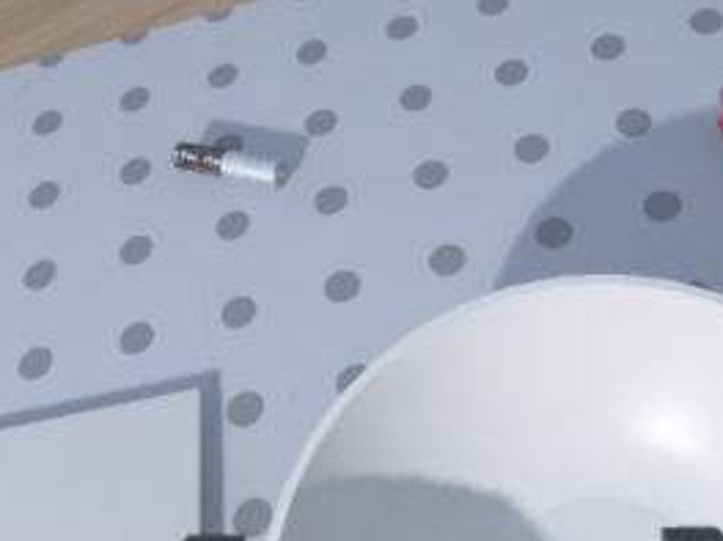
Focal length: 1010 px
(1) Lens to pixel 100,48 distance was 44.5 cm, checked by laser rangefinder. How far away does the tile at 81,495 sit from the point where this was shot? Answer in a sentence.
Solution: Along the camera's viewing axis, the tile at 81,495 is 32.9 cm out.
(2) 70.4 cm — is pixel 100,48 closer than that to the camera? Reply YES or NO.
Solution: YES
